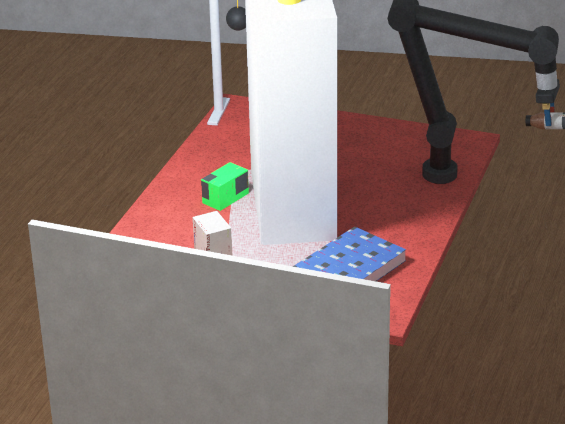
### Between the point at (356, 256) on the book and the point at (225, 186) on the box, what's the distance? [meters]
0.45 m

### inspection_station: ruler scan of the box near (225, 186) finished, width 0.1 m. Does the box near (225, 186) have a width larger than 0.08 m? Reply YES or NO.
YES

